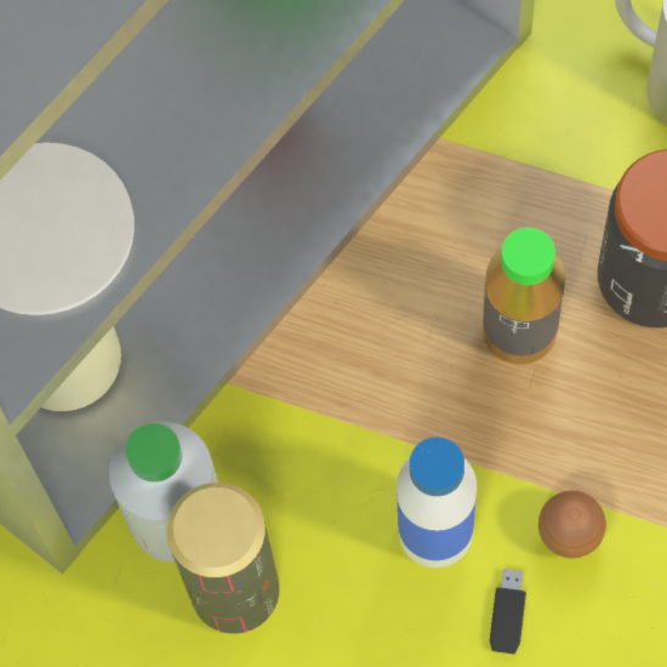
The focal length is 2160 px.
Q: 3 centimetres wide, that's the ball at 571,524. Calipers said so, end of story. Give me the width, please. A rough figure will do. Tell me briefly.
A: Based on your figure, 3 centimetres.
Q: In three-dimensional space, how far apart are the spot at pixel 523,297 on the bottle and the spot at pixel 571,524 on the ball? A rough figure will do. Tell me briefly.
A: 10 centimetres
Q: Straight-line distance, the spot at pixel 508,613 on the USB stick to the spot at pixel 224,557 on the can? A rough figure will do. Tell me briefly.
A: 16 centimetres
